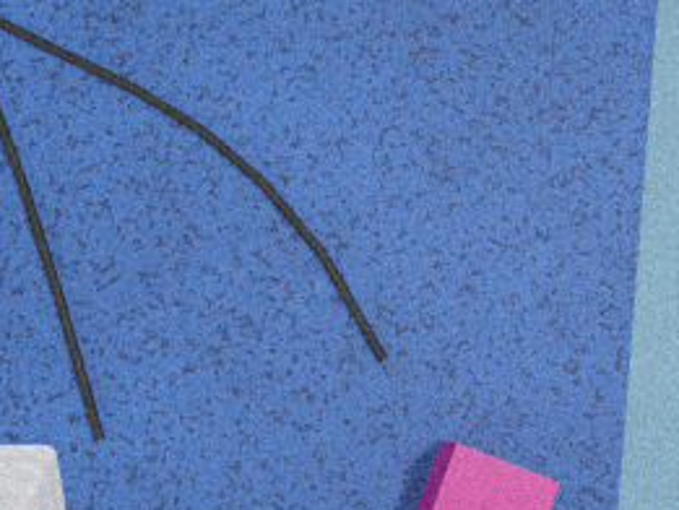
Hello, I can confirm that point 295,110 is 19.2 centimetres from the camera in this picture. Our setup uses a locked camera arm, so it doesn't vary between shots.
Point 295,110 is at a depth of 19.2 centimetres.
